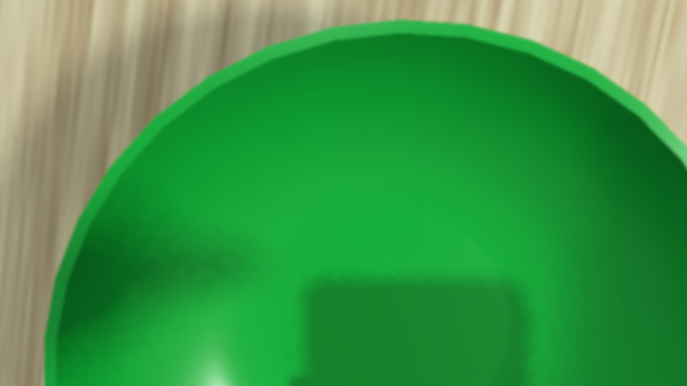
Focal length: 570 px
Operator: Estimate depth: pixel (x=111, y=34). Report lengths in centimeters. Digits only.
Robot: 17
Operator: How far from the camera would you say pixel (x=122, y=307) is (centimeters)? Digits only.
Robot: 16
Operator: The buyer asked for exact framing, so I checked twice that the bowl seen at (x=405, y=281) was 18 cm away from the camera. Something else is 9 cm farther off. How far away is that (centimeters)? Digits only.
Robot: 27
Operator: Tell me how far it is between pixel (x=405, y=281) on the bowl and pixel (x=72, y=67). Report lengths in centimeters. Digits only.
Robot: 12
